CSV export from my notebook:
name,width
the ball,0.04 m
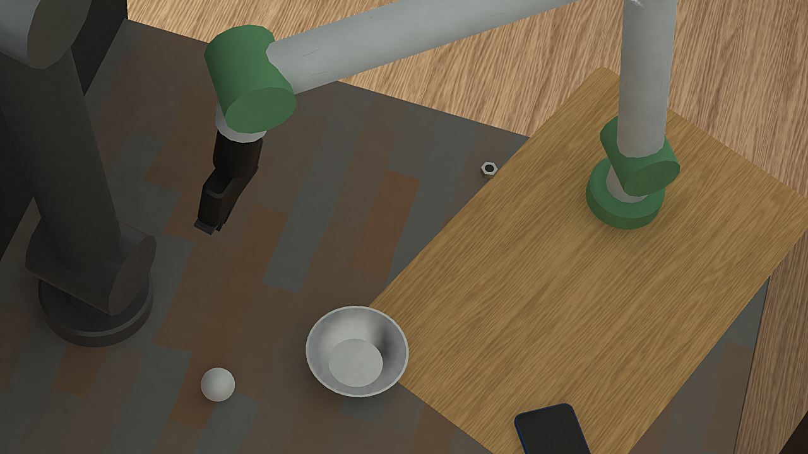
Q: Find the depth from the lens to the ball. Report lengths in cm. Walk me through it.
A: Actual size = 4.0 cm (as stated)
Opposite edges: (203, 377), (232, 391)
Size in the image = √((232 - 203)² + (391 - 377)²) = 32 px
Focal length ≈ 1670 px
Depth = focal length · actual size / size in the image = 1670 · 4.0 / 32 = 208.8 cm
